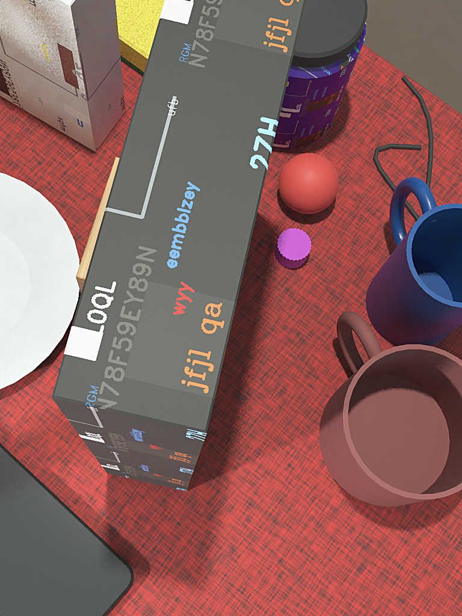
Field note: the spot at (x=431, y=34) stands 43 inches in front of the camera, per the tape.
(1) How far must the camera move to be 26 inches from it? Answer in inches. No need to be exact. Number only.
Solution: 17
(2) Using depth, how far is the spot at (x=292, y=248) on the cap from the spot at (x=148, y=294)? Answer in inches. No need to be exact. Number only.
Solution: 12
